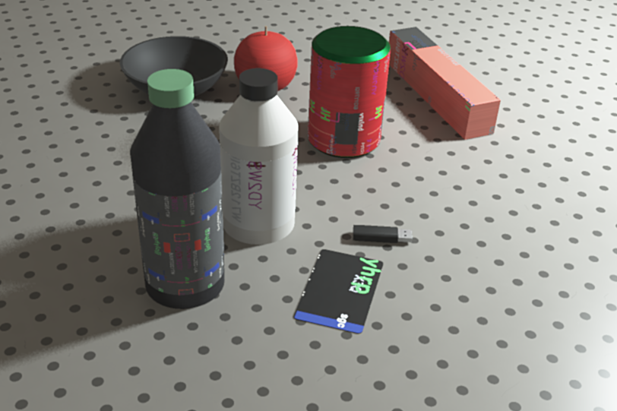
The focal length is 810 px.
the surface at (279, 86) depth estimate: 87.1 centimetres.
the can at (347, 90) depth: 74.7 centimetres.
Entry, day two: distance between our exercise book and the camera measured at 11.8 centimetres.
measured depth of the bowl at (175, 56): 92.2 centimetres.
